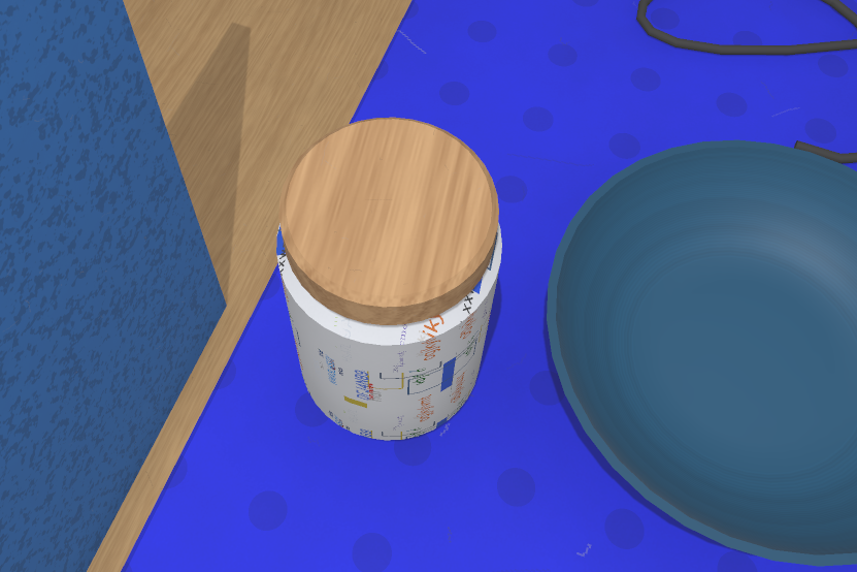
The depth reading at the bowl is 33.7 centimetres.
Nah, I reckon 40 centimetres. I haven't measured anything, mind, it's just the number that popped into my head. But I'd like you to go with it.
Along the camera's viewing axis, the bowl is 33.7 centimetres out.
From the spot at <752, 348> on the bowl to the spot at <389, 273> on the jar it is 16.3 centimetres.
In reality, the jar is 5.7 centimetres wide.
